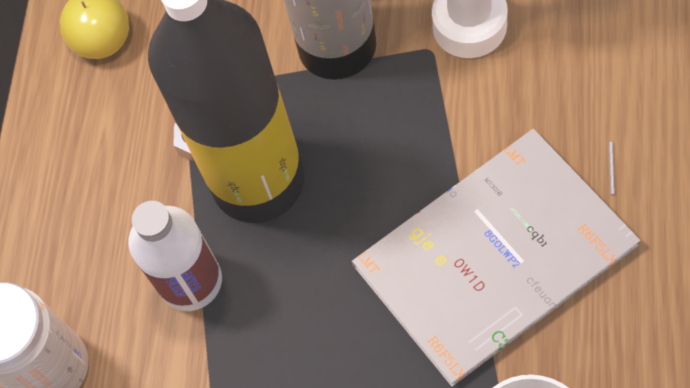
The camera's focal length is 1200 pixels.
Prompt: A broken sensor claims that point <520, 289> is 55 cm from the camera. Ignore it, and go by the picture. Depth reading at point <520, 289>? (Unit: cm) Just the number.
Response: 102.7

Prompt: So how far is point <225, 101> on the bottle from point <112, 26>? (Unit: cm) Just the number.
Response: 29.9

